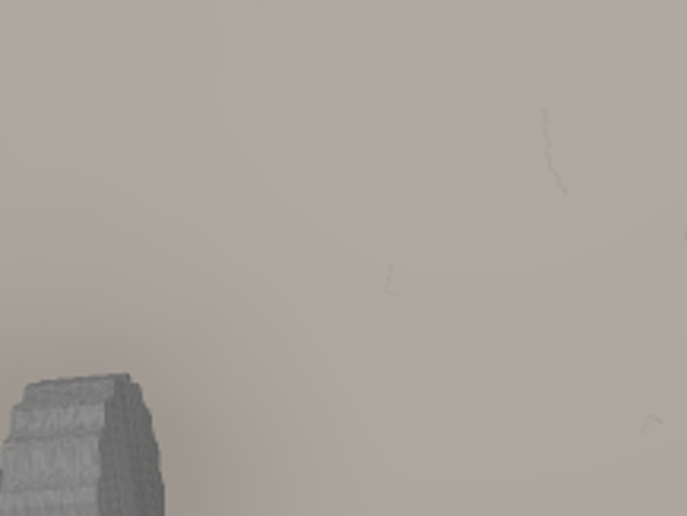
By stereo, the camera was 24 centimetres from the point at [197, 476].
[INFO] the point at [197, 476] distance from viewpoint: 24 centimetres
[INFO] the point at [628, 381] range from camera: 24 centimetres
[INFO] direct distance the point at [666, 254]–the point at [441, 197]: 5 centimetres
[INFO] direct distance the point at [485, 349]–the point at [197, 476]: 7 centimetres
